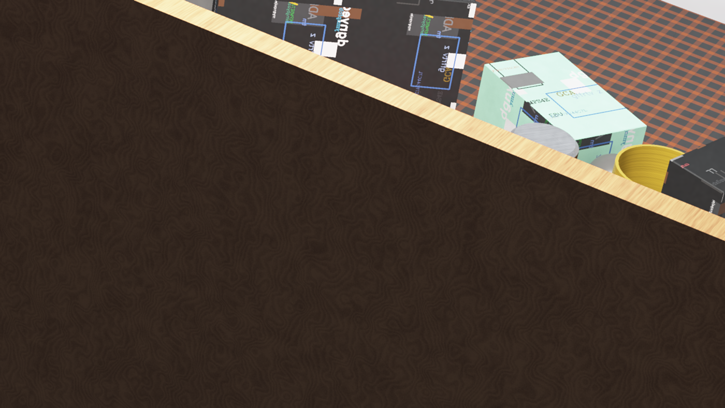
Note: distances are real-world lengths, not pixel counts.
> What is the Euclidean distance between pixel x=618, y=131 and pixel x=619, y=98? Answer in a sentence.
As the crow flies, pixel x=618, y=131 to pixel x=619, y=98 is 0.2 meters.
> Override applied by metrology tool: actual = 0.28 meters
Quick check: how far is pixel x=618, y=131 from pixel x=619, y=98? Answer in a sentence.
Measured point to point, pixel x=618, y=131 and pixel x=619, y=98 are 0.28 meters apart.
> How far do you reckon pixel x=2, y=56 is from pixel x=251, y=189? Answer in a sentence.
A straight line from pixel x=2, y=56 to pixel x=251, y=189 would be 0.24 meters long.
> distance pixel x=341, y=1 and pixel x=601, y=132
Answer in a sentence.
The vector from pixel x=341, y=1 to pixel x=601, y=132 has a length of 0.61 meters.
